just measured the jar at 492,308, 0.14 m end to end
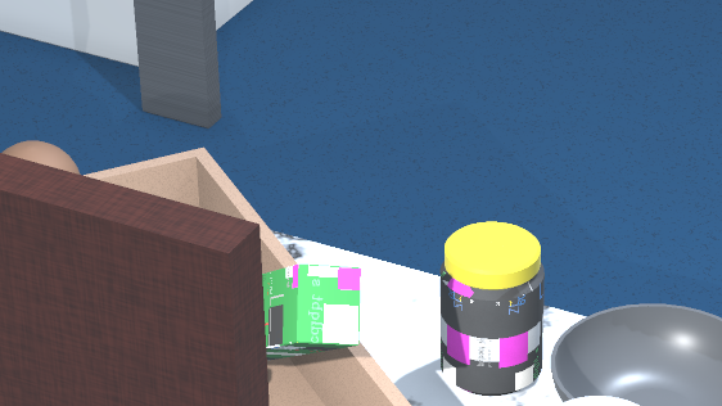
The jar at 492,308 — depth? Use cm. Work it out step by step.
True size = 14.0 cm (as stated)
Opposite edges: (492, 222), (492, 395)
Size in pixels = 395 - 222 = 173 px
Focal length ≈ 2550 px
Depth = focal length × true size / size in pixels = 2550 × 14.0 / 173 = 206.4 cm
